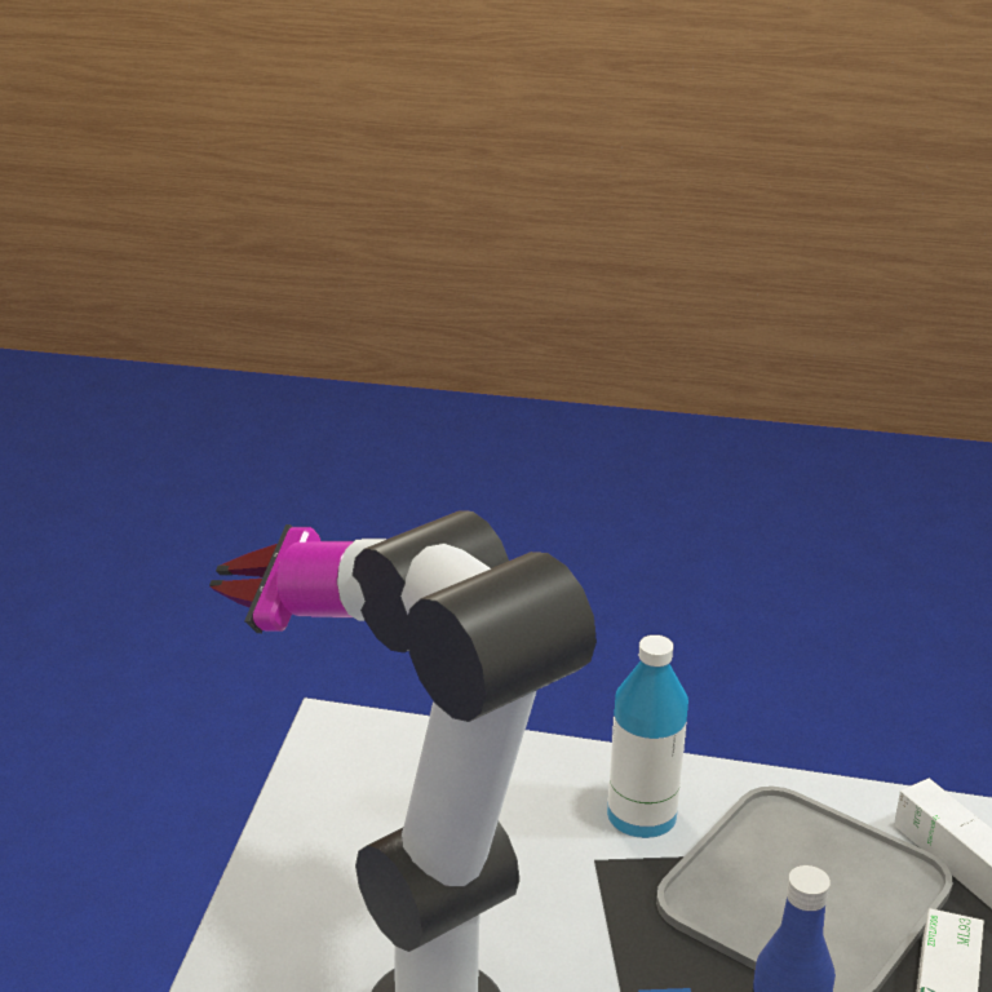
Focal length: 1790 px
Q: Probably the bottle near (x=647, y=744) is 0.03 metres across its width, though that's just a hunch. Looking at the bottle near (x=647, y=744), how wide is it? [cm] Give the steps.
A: Depth ≈ 166.4 cm
Edges: (612, 733), (683, 739)
Size in the image = sqrt((683 - 612)^2 + (739 - 733)^2) = 71 px
Actual size = depth * size in the image / focal length = 166.4 * 71 / 1790 = 6.6 cm
